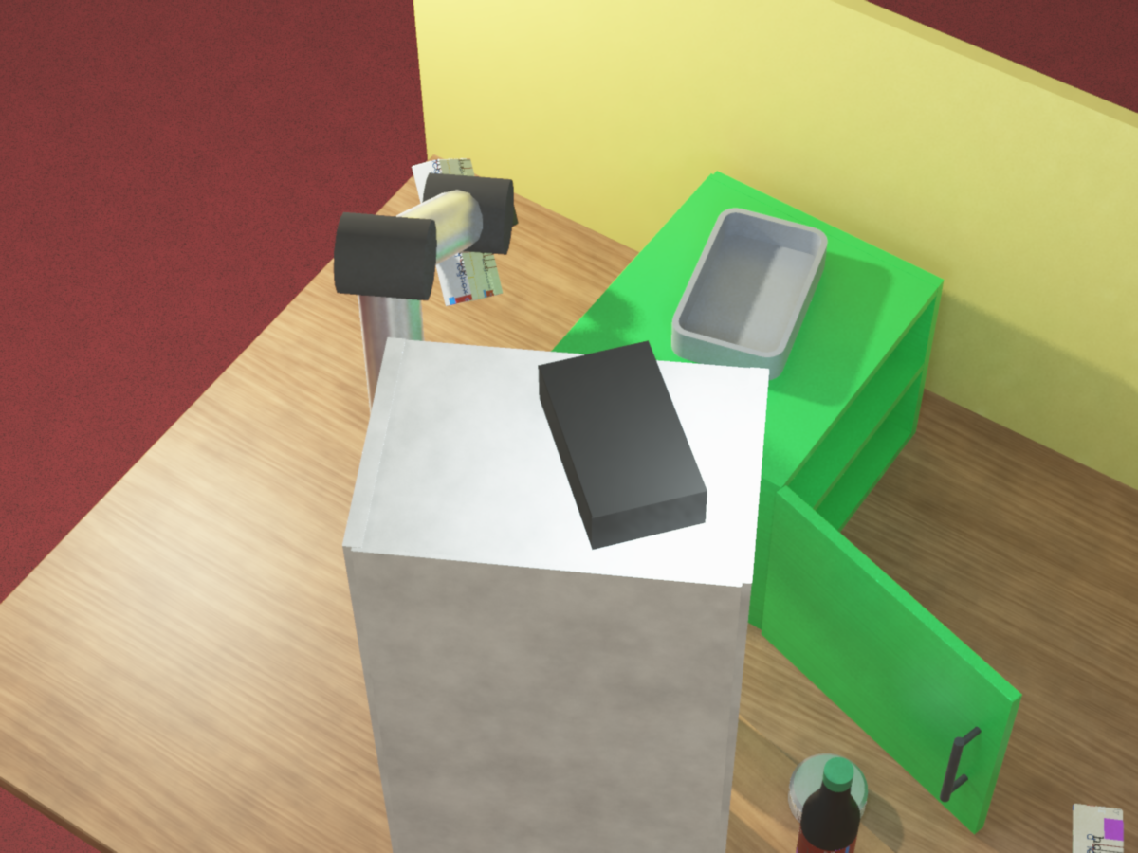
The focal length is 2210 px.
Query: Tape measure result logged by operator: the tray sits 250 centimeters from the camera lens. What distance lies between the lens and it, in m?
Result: 2.5m
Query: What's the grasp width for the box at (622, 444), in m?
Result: 0.1m
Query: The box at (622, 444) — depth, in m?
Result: 1.72m
